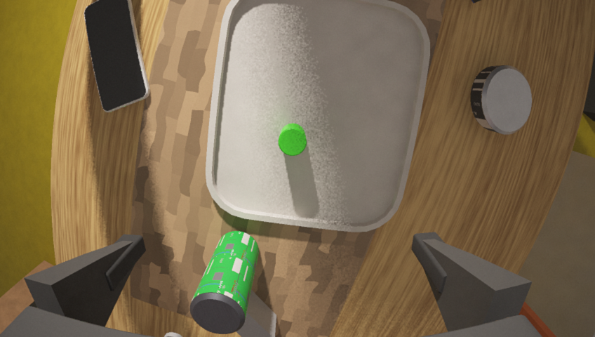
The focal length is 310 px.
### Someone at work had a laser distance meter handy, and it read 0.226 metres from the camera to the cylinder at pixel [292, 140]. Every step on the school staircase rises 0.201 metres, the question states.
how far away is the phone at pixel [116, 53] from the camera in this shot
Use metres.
0.232

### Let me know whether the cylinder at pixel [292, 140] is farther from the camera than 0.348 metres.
No.

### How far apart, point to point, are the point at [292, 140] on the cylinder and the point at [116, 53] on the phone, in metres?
0.182

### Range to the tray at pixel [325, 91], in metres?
0.248

